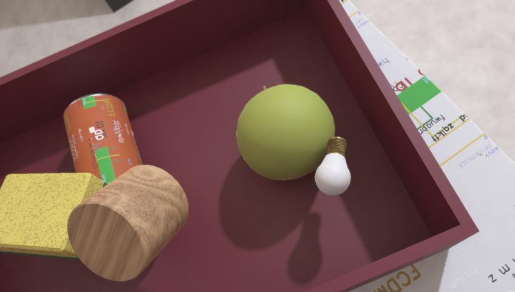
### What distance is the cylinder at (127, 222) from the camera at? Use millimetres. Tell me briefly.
The cylinder at (127, 222) sits about 250 millimetres away.

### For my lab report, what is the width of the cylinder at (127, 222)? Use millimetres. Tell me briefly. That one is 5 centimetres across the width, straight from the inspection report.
Using the given value, 50 millimetres.

